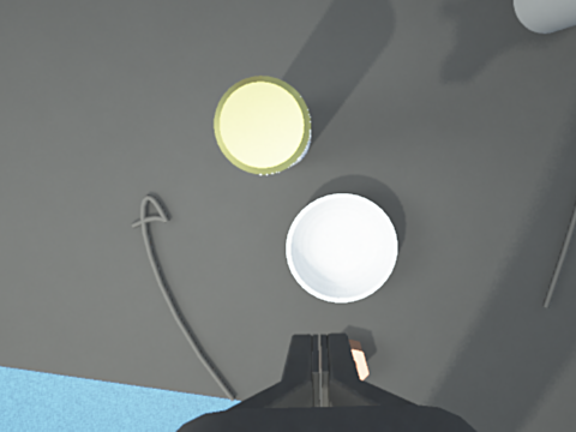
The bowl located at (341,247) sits 0.352 m from the camera.
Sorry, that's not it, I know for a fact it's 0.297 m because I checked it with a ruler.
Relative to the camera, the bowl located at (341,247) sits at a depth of 0.297 m.
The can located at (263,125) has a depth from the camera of 0.179 m.
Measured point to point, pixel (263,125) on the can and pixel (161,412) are 1.07 m apart.
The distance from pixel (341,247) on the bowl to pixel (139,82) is 0.191 m.
